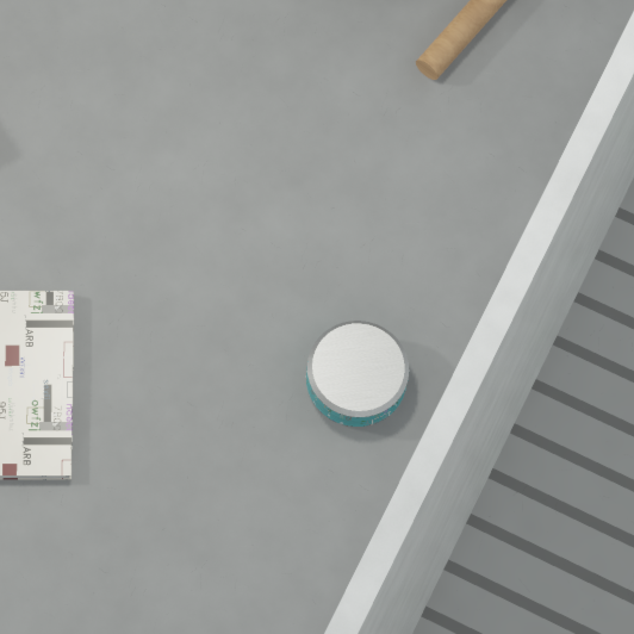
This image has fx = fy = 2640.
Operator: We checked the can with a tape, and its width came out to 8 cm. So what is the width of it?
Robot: 8 cm
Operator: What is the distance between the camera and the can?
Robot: 208 cm
